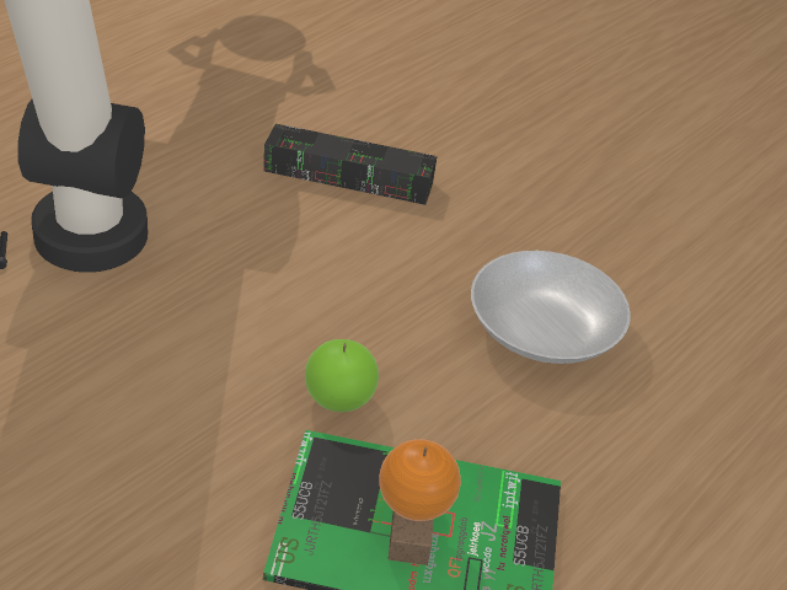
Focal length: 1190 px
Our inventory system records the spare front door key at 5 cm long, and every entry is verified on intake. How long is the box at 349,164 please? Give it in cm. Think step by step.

Depth: about 140.8 cm
Endpoints: (264, 145), (432, 180)
Apparent size = sqrt((432 - 264)^2 + (180 - 145)^2) = 172 px
Physical size = depth * apparent size / focal length = 140.8 * 172 / 1190 = 20.4 cm
